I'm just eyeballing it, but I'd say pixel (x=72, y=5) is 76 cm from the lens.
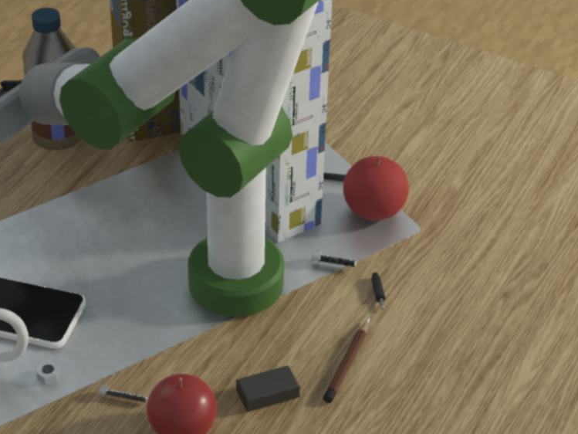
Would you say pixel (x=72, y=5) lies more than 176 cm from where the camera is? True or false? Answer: true
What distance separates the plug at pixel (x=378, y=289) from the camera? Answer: The plug at pixel (x=378, y=289) sits about 144 cm away.
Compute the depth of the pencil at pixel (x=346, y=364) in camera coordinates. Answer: Roughly 137 cm from the viewpoint.
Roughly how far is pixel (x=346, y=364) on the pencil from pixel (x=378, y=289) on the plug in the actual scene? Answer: Around 11 cm, point to point.
